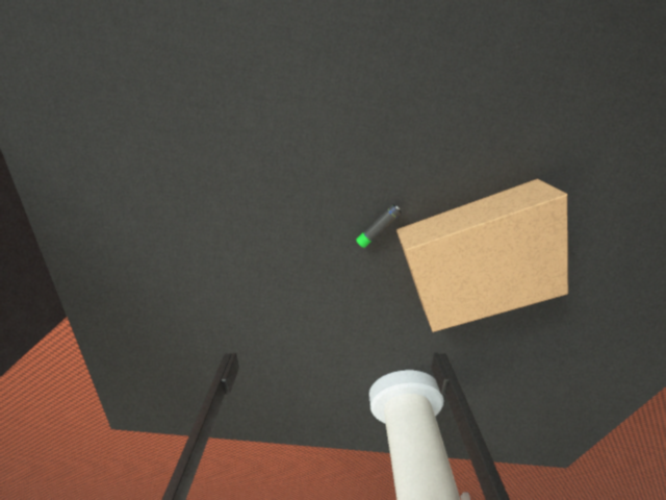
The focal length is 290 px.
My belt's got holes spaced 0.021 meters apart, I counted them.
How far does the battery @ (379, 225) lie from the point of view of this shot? 0.245 meters
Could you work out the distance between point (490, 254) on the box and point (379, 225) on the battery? 0.09 meters
